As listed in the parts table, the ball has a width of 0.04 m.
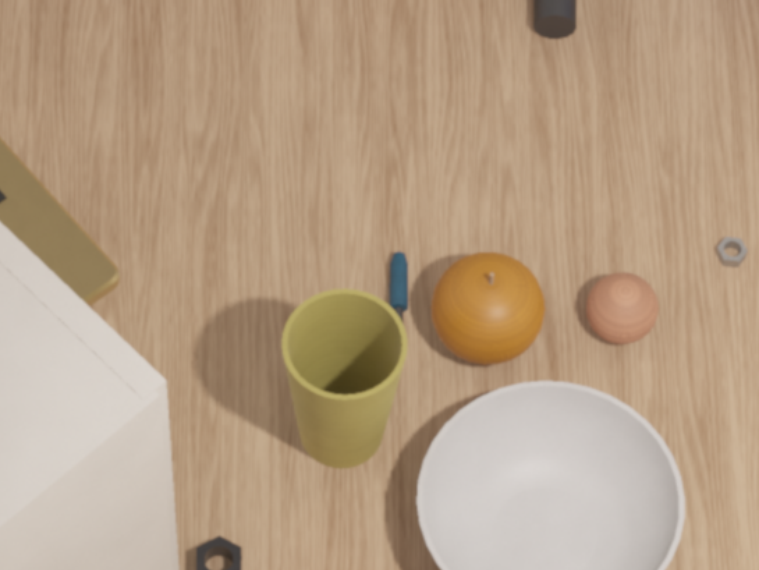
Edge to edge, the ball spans 0.04 m.
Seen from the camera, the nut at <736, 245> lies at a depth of 1.92 m.
